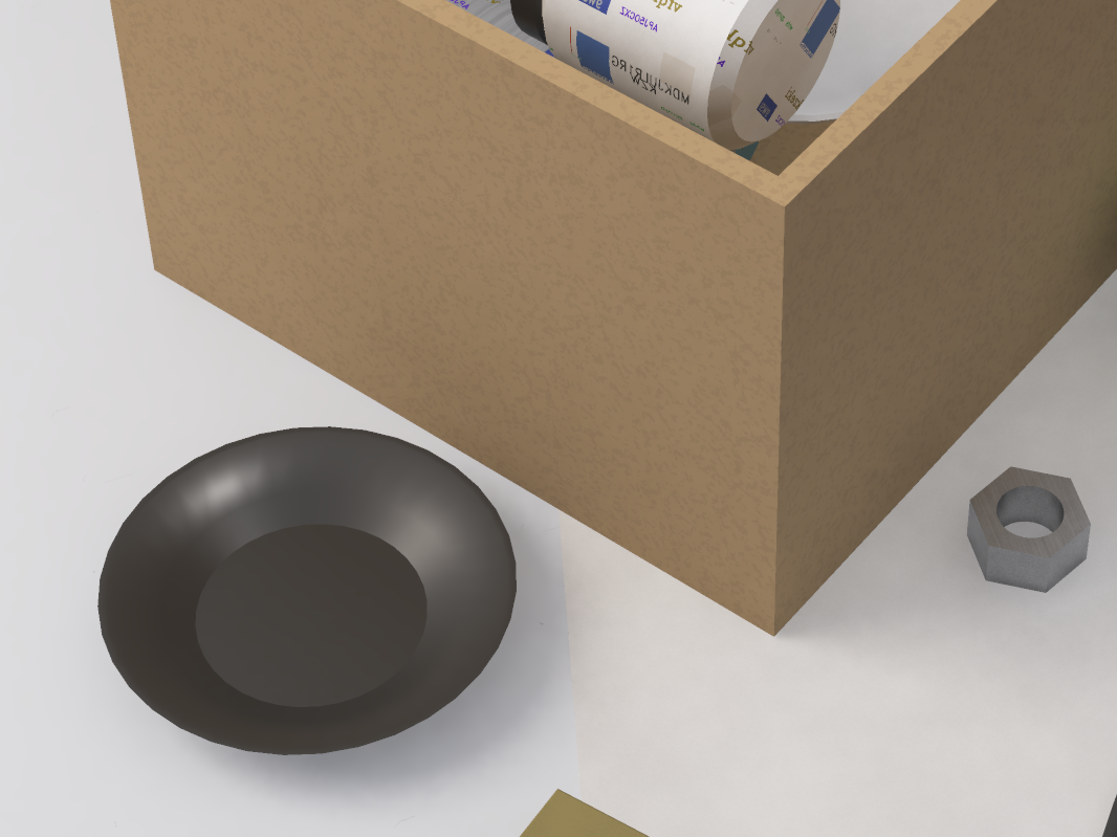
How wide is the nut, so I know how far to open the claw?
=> About 4 centimeters.
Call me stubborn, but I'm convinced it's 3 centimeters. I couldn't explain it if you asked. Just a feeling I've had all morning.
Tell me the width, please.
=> About 4 centimeters.
